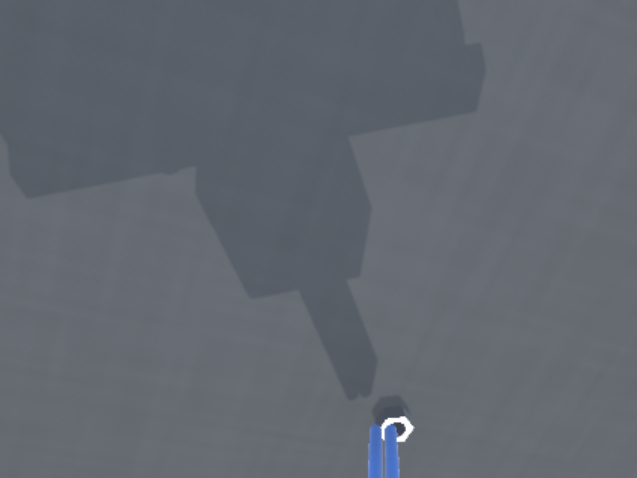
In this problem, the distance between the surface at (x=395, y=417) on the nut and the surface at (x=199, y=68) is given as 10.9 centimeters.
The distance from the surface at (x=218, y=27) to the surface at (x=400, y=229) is 6.3 centimeters.
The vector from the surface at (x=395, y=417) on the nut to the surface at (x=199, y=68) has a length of 10.9 centimeters.
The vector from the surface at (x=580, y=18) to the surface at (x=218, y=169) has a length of 8.9 centimeters.
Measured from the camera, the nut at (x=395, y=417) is 16.9 centimeters away.
